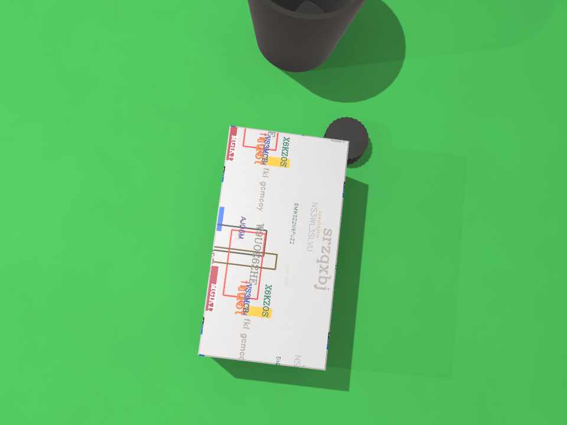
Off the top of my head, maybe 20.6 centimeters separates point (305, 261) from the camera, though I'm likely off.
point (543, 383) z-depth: 42.5 centimeters
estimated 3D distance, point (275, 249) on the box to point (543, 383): 20.1 centimeters
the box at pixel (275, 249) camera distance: 36 centimeters
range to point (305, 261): 36 centimeters
